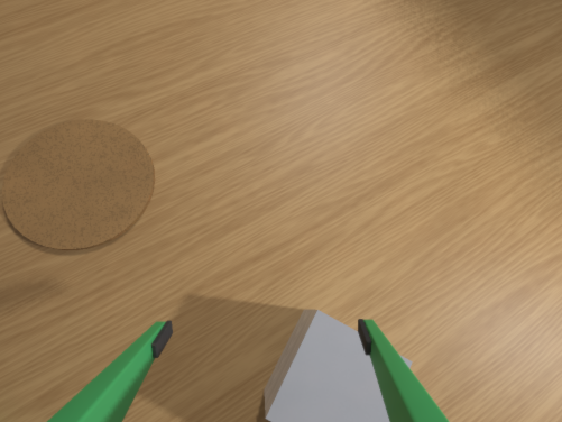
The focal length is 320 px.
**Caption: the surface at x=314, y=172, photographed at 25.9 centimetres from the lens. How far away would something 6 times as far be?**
155.4 centimetres

